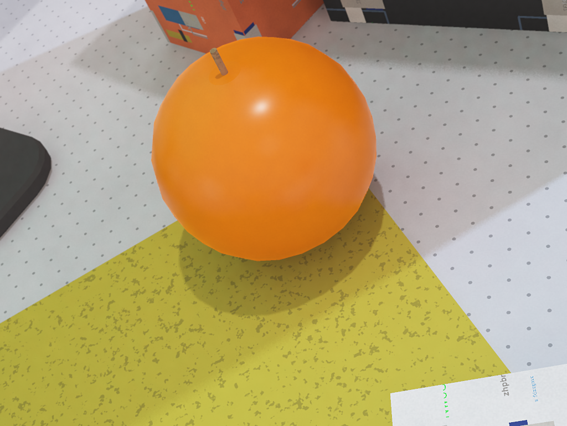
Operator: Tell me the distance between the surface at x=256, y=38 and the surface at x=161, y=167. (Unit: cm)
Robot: 5.8 cm
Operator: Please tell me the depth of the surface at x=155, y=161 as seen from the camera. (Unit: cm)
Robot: 32.2 cm
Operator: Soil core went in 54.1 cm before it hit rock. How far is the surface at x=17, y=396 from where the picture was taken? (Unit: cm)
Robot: 35.1 cm
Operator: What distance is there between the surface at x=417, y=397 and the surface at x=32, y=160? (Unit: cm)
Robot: 24.6 cm
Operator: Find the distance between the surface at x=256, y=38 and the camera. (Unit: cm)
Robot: 32.6 cm
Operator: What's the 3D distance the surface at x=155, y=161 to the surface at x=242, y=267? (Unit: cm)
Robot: 5.9 cm
